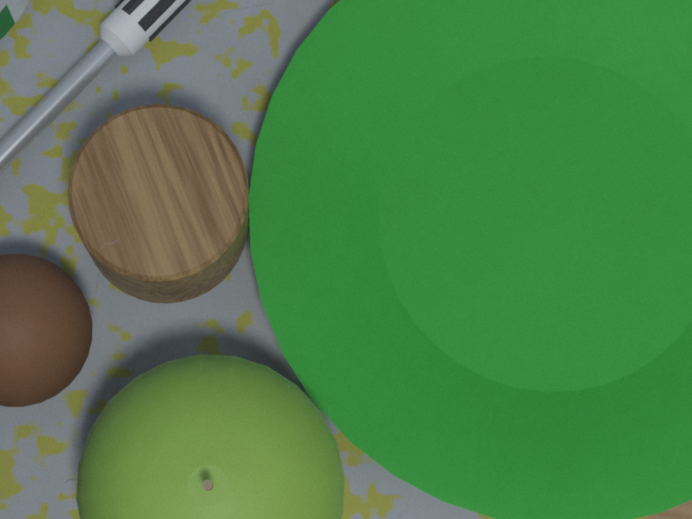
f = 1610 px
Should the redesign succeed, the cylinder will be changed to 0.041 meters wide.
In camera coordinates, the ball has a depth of 0.429 meters.
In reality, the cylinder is 0.048 meters wide.
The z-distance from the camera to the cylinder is 0.43 meters.
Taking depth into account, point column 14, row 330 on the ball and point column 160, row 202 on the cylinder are 0.051 meters apart.
